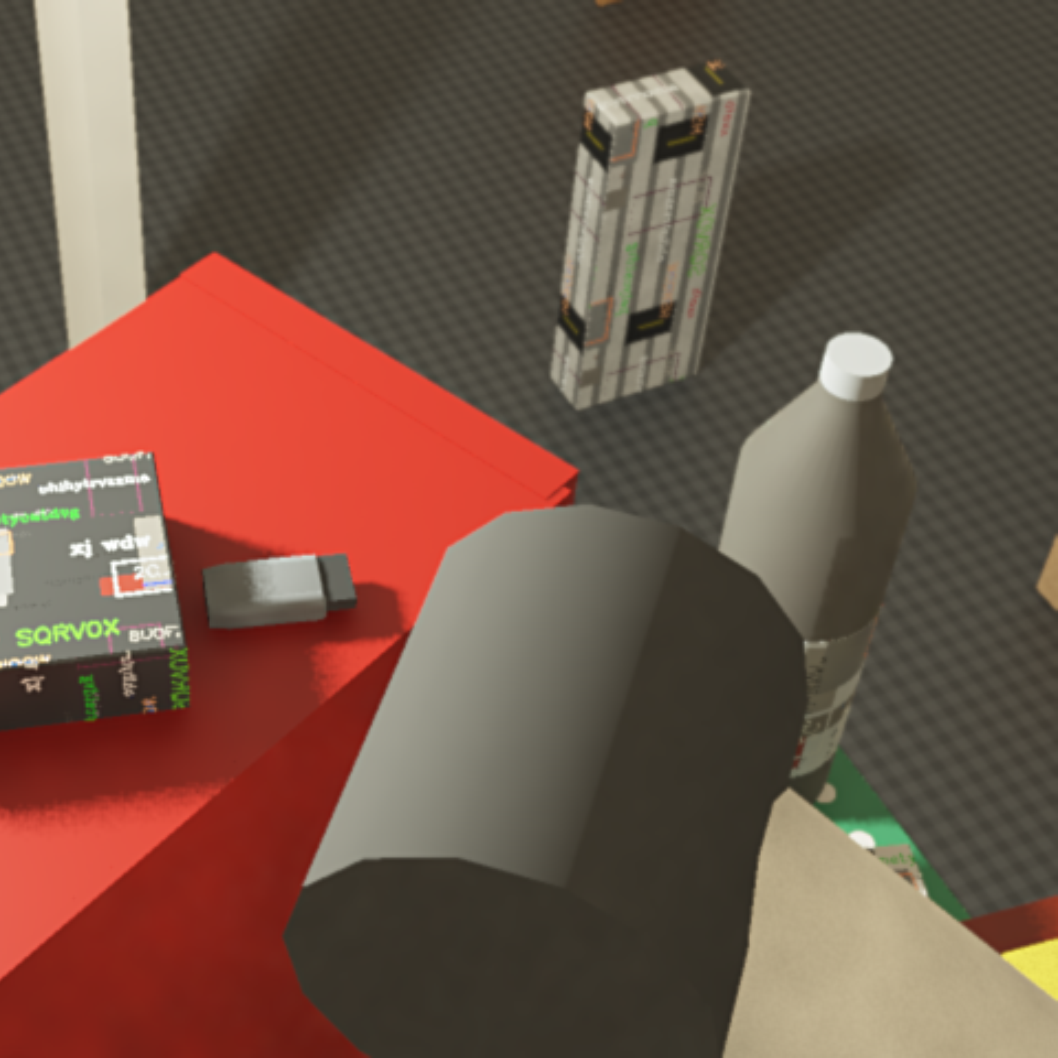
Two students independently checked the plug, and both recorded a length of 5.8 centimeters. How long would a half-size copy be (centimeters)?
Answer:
2.9 centimeters
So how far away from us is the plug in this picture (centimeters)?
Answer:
81.4 centimeters
